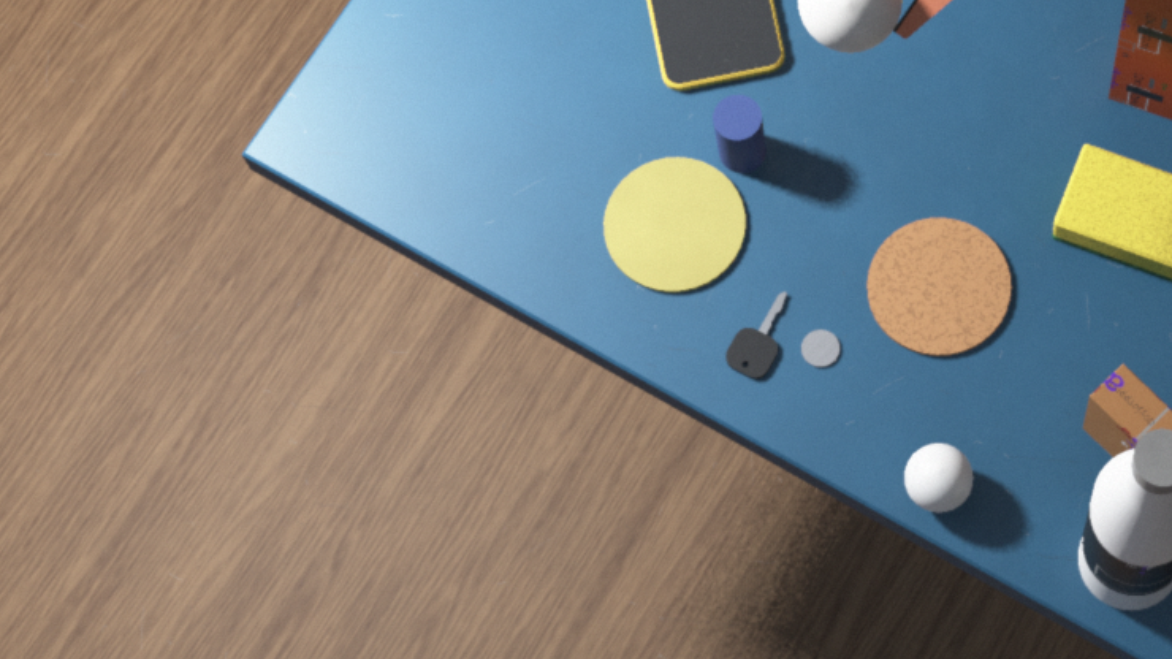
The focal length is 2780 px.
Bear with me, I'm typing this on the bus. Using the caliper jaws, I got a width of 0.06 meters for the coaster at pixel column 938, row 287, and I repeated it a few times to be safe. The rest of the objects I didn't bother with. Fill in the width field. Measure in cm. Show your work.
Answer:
True span = 6.0 cm, as given
There's nothing to calculate: the width is 6.0 cm.
